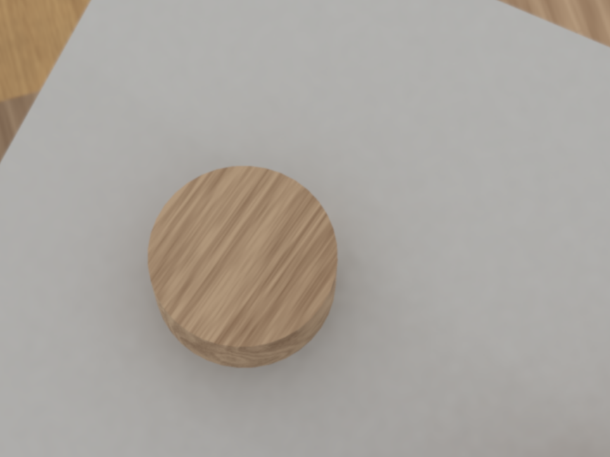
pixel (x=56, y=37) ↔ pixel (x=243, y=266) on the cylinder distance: 164.9 centimetres
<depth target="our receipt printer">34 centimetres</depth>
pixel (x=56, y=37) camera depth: 204.4 centimetres
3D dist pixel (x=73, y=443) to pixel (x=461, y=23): 15.5 centimetres
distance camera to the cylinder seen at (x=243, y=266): 43.4 centimetres
